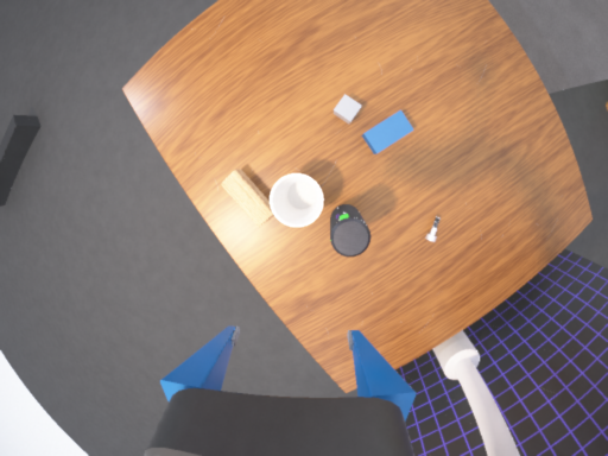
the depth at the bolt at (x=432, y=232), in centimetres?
46.5 cm.
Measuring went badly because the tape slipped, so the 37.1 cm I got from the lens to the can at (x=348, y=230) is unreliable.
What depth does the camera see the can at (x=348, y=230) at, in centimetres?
35.6 cm.
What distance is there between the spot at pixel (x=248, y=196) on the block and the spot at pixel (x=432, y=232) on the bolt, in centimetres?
32.4 cm.
